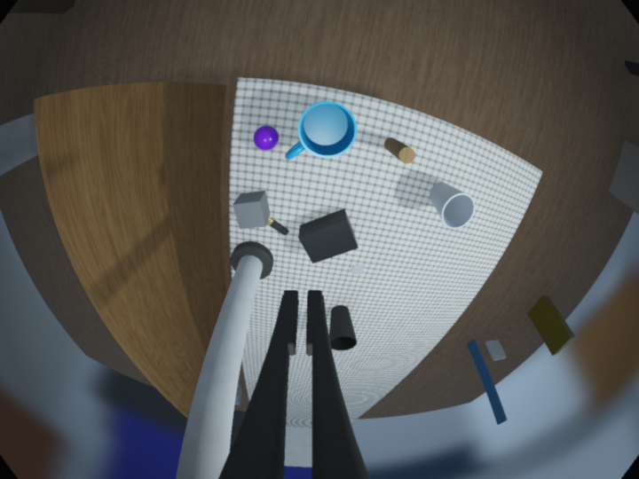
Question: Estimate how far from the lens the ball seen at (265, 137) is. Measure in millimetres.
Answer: 320 mm.

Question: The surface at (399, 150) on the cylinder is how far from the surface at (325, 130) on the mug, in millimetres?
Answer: 123 mm.

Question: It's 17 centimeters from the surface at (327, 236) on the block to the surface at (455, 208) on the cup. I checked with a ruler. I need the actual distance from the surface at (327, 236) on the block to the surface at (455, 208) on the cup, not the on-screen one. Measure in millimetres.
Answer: 170 mm.

